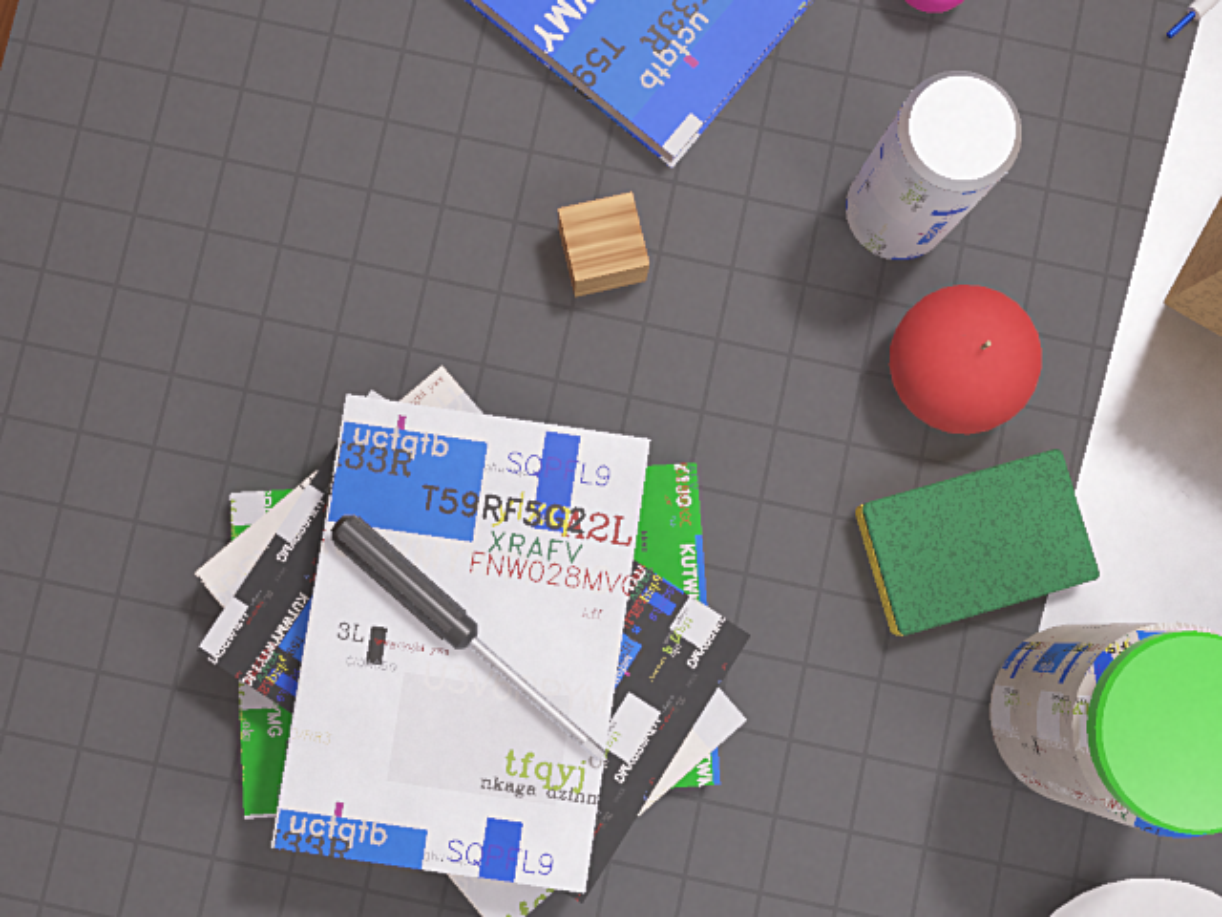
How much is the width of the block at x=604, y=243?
3.8 cm
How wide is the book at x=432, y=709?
13.5 cm
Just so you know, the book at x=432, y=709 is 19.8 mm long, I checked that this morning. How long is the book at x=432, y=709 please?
I think there's been a mix-up: it looks like 19.8 cm, not 19.8 mm.
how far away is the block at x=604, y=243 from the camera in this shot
76.4 cm
